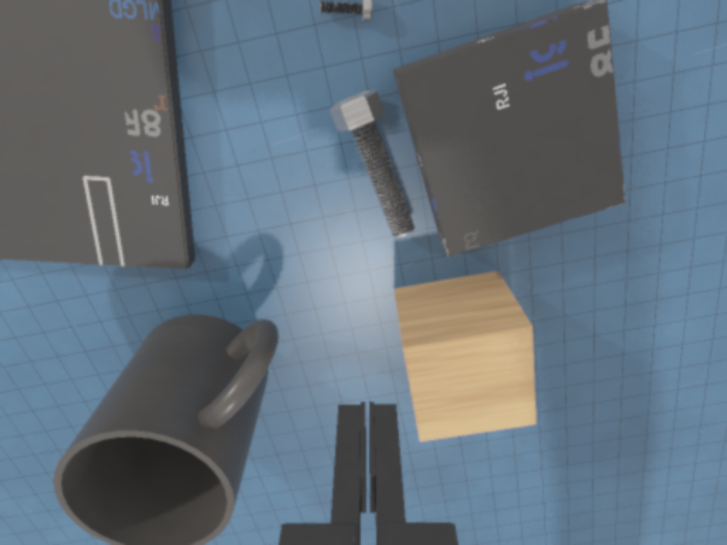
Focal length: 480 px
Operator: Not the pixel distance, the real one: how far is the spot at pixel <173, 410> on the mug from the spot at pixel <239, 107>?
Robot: Around 13.1 centimeters
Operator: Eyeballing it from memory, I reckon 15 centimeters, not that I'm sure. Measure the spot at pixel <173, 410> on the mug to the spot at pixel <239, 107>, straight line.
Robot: Around 13.1 centimeters
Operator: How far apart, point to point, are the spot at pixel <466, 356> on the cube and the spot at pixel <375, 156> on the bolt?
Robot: Around 9.4 centimeters
